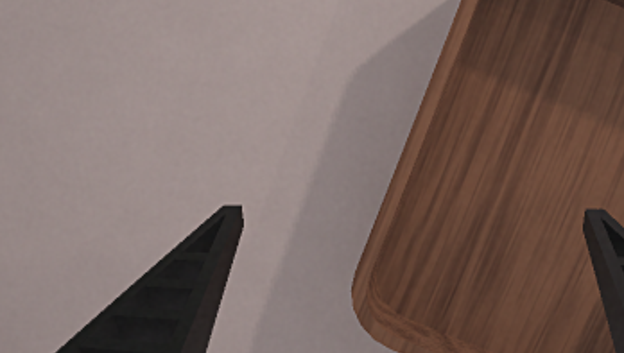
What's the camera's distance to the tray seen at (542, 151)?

About 26.8 centimeters

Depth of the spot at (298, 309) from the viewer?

About 30.4 centimeters

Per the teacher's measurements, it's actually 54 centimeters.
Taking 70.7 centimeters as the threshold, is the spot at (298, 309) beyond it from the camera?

No

